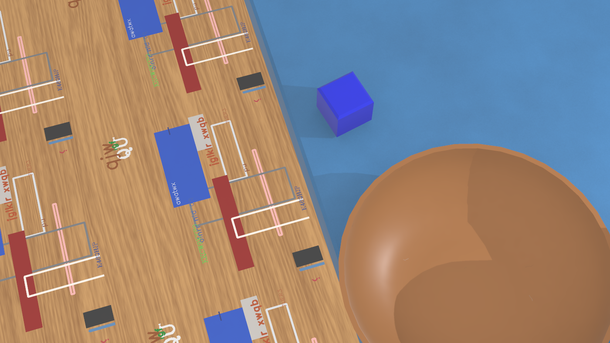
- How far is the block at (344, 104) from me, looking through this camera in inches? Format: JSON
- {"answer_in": 22.4}
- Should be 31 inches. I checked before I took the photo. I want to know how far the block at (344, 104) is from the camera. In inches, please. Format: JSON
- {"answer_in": 31}
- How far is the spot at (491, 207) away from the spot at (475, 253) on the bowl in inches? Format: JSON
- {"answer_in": 1.6}
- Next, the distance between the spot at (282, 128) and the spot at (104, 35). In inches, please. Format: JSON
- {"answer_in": 17.1}
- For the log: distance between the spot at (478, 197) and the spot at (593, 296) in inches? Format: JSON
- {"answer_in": 4.7}
